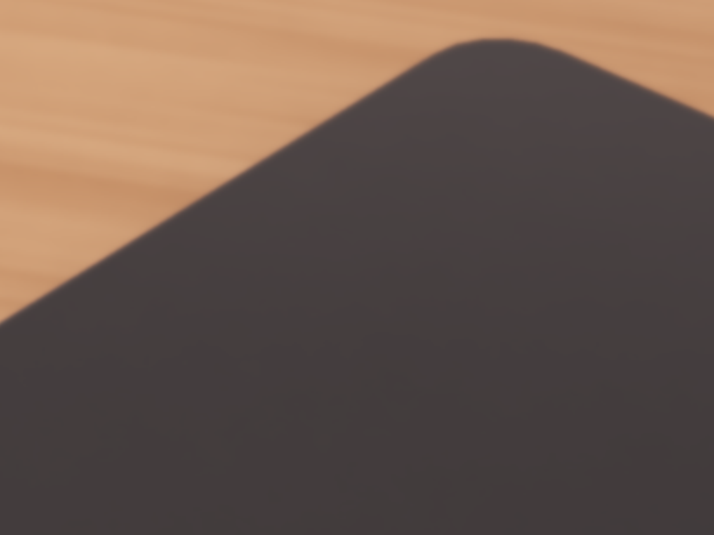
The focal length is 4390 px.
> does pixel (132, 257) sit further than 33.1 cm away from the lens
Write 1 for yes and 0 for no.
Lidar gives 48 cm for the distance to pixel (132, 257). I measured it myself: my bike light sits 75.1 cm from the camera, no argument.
1.
